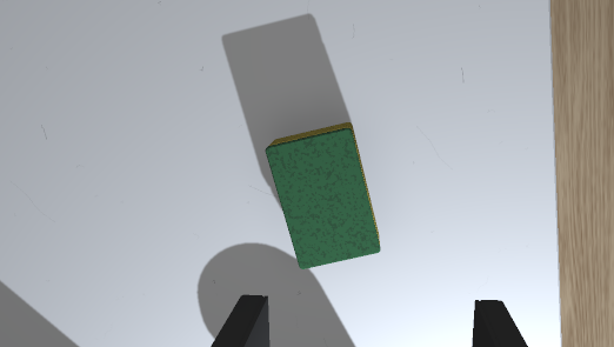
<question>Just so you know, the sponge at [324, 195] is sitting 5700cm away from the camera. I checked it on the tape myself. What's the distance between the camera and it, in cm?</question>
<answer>About 36.1cm, going by the photo. Is 5700cm a typo?</answer>
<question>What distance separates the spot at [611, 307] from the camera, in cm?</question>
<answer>It's about 112.9cm away.</answer>
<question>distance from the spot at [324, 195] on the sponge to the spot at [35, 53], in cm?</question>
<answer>About 25cm apart.</answer>
